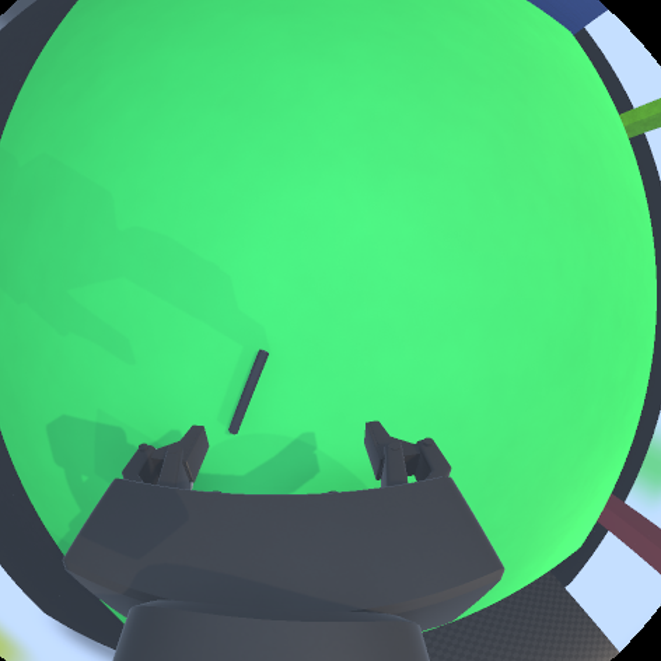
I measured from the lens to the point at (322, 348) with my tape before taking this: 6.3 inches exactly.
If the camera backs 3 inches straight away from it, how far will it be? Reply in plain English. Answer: That comes to 9.3 inches.
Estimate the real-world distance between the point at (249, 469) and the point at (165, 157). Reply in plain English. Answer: Straight line: 8.5 inches.
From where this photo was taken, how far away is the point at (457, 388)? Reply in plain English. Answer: 7 inches.
